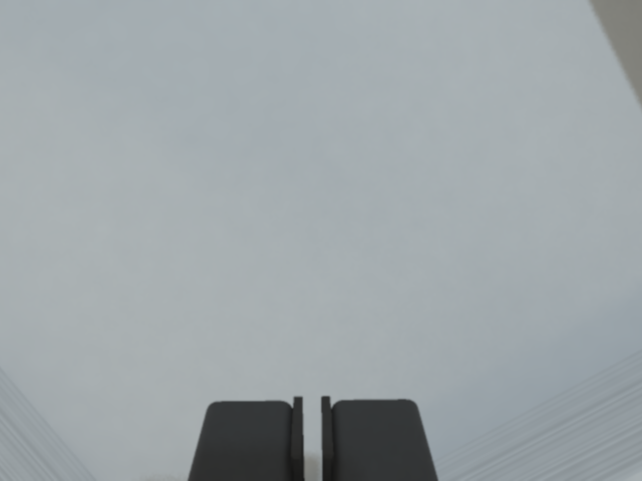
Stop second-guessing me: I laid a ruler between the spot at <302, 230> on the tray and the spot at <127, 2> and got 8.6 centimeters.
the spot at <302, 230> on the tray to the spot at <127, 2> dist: 8.6 centimeters
